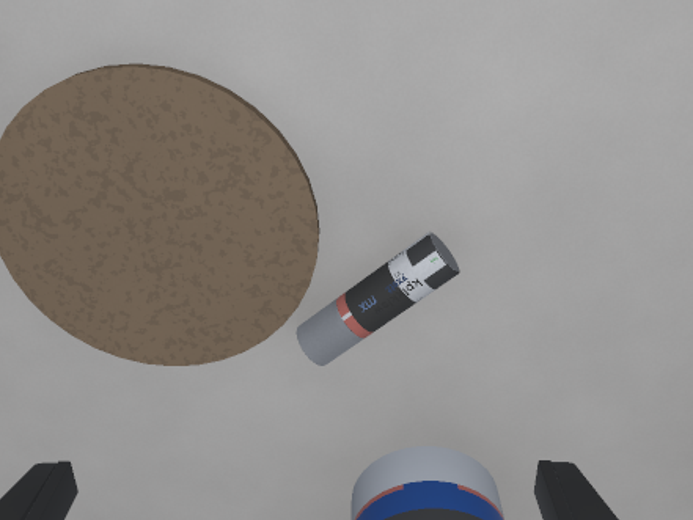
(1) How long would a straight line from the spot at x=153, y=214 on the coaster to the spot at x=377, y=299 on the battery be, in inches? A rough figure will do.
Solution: About 3 inches.
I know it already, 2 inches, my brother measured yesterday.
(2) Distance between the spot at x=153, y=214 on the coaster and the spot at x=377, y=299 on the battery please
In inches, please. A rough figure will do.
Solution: According to the information above, 2 inches.
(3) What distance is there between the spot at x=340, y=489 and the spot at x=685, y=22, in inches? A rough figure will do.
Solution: Straight line: 5 inches.
